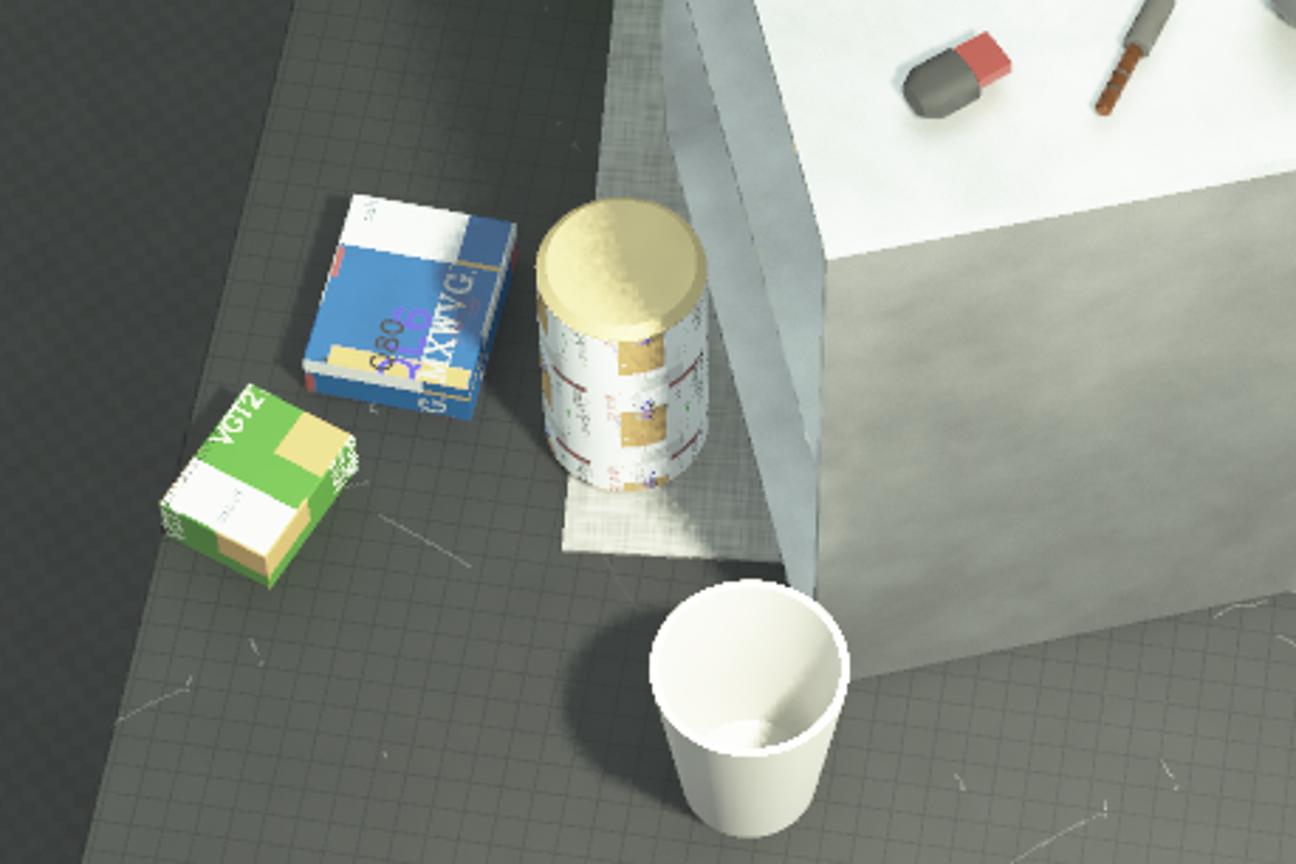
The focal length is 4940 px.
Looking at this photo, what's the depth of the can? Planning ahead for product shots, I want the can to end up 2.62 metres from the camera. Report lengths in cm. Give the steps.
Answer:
Actual size ≈ 6.4 cm
Edges: (540, 344), (707, 344)
Size in the image = 707 − 540 = 167 px
Depth = focal length × actual size / size in the image = 4940 × 6.4 / 167 = 189.3 cm
